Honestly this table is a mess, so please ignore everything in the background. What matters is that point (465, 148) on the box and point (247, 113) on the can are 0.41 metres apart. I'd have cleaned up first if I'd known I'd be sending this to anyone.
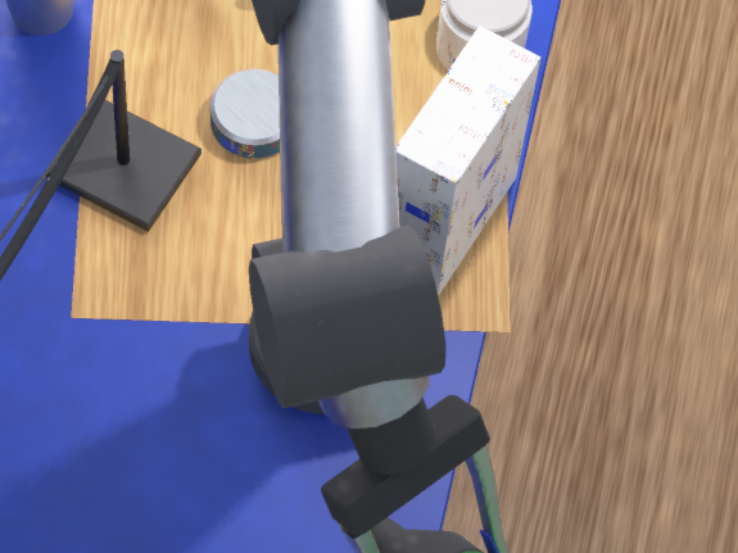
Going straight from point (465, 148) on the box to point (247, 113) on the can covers 0.41 metres.
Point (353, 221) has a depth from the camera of 2.49 metres.
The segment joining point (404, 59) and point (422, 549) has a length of 0.95 metres.
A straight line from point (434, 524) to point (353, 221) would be 0.78 metres long.
